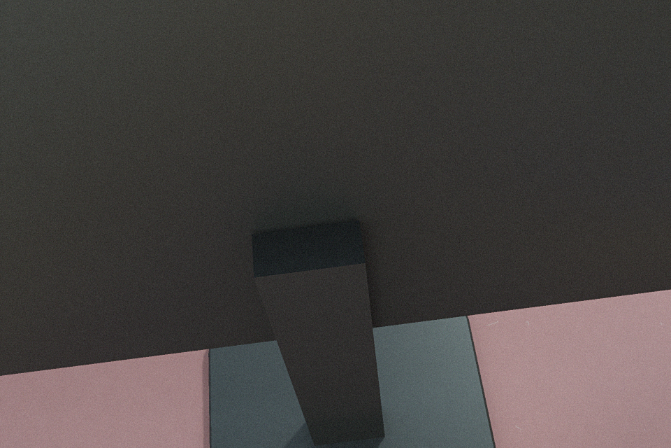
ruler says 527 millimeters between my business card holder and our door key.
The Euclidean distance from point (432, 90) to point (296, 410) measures 372 millimeters.
